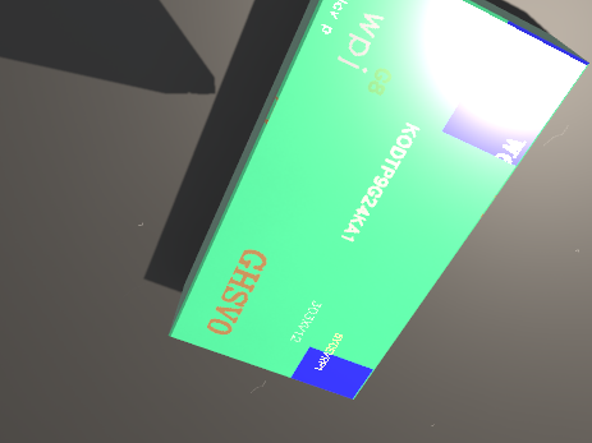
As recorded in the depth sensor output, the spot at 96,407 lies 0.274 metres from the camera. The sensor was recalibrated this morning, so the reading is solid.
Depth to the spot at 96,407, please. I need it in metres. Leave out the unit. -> 0.274
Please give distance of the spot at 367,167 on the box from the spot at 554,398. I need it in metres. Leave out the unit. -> 0.157
